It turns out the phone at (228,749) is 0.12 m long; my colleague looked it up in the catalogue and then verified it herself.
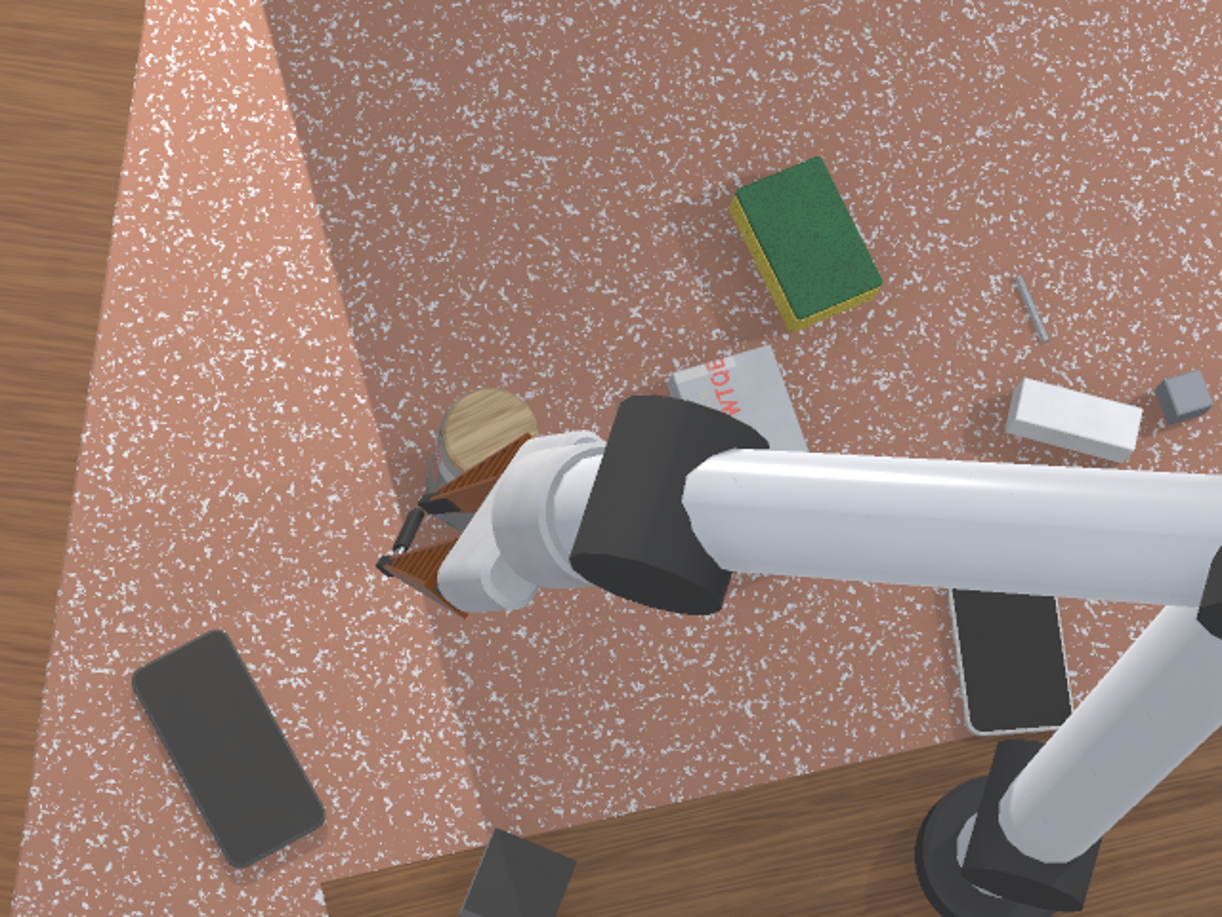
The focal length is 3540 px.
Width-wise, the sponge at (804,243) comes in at 0.06 m.
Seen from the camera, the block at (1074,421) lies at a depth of 1.94 m.
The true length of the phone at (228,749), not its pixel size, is 0.12 m.
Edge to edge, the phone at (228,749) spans 0.06 m.
